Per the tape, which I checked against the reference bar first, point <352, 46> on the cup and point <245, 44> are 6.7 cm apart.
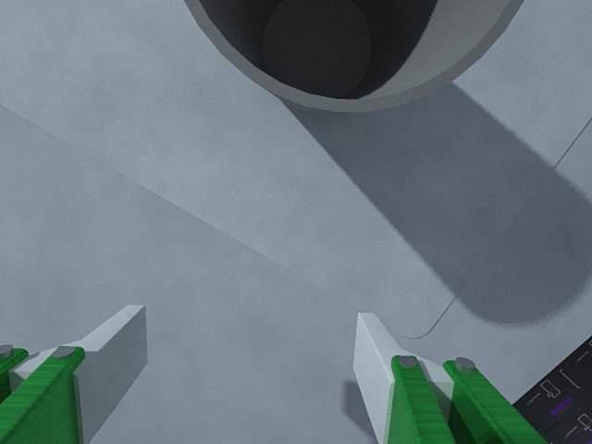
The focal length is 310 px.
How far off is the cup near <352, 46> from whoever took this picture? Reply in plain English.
It's 15.8 cm away.

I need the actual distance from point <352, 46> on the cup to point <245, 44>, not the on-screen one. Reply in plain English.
6.7 cm

